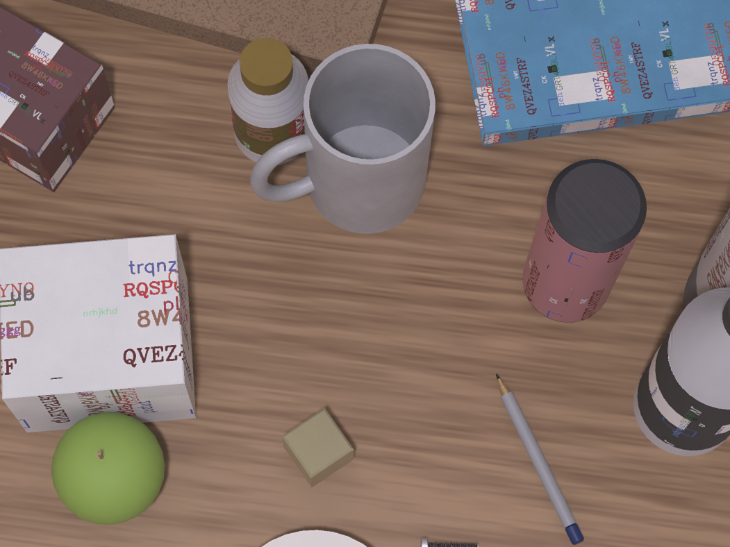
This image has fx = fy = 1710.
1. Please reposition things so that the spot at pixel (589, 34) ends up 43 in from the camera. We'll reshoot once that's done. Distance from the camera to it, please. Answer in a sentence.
The camera depth at the spot at pixel (589, 34) is 41.9 in.
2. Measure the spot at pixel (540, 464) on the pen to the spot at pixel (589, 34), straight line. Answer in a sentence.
Measured in 3D, the distance from the spot at pixel (540, 464) on the pen to the spot at pixel (589, 34) is 10.7 in.
